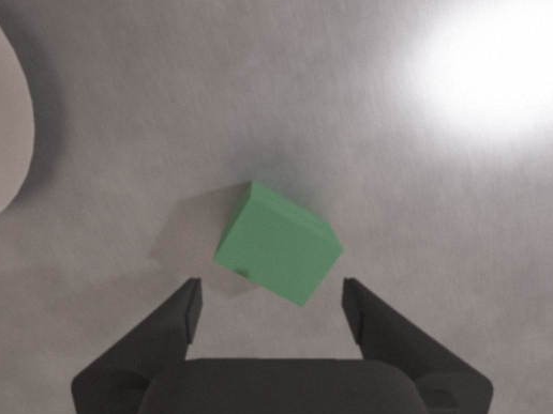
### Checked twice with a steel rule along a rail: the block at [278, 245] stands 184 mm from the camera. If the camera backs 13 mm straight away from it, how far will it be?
197 mm

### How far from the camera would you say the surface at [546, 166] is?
221 mm

